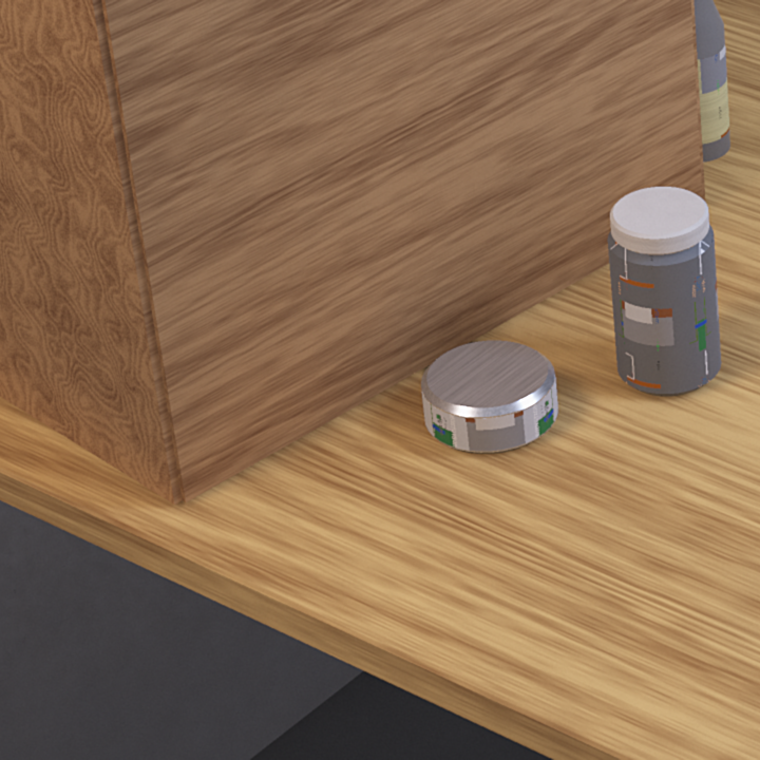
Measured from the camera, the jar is 7.3 ft away.
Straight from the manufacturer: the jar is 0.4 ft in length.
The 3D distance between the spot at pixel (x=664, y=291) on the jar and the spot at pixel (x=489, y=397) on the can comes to 0.4 ft.
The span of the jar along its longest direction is 0.4 ft.
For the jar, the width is 0.2 ft.
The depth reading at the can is 6.7 ft.
